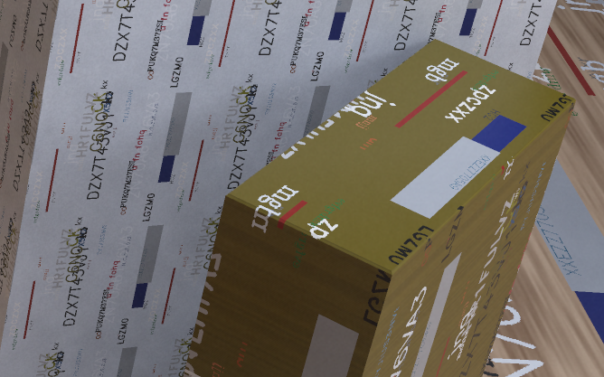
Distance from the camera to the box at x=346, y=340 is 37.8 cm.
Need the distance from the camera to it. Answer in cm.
37.8 cm.
